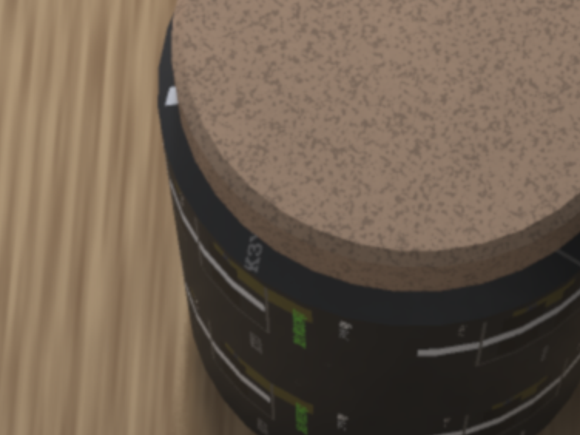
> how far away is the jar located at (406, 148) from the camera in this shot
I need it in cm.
37
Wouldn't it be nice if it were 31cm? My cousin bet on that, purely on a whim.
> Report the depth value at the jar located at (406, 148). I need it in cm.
37
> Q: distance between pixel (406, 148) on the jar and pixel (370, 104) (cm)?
1
